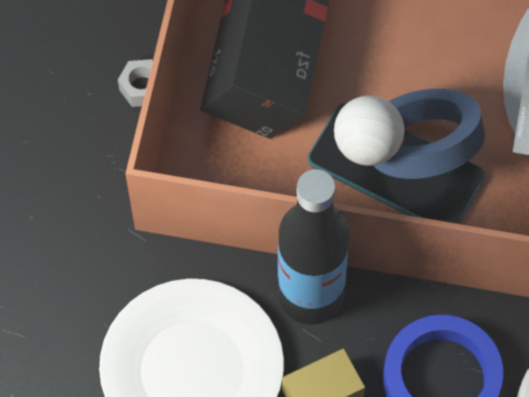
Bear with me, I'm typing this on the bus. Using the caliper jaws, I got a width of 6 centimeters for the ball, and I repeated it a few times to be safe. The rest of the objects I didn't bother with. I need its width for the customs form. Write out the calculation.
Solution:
Actual size = 6.0 cm, as given
So the width is 6.0 cm.
